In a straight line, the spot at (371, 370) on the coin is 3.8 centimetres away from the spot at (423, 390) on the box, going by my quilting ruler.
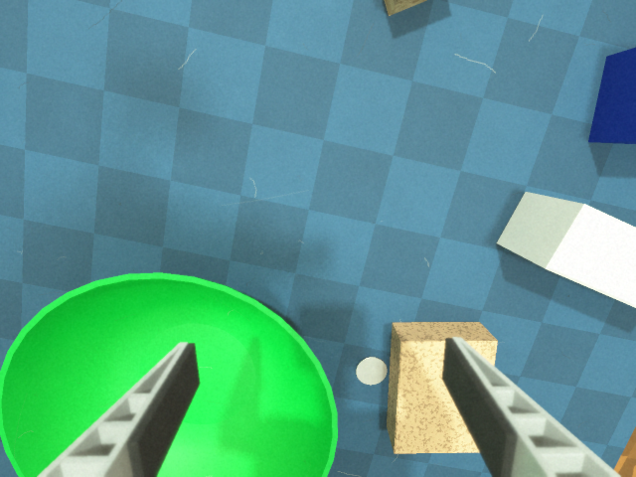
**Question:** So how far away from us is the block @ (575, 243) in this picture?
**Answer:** 17.8 centimetres.

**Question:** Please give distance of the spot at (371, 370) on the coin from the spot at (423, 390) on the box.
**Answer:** 3.8 centimetres.

